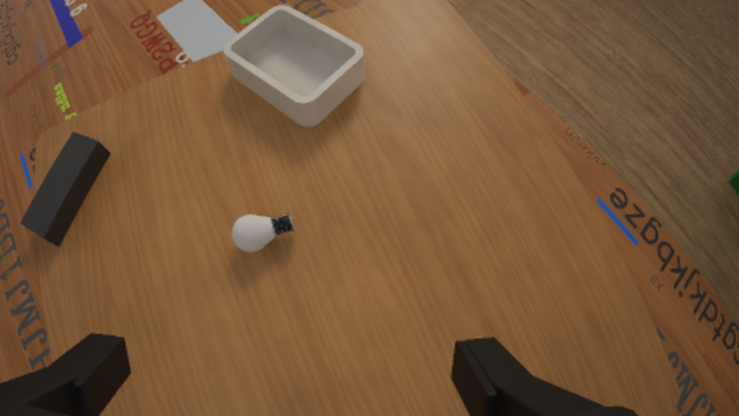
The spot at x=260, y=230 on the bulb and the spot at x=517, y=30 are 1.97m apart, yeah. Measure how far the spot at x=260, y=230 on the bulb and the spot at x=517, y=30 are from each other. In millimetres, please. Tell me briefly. 1970 millimetres
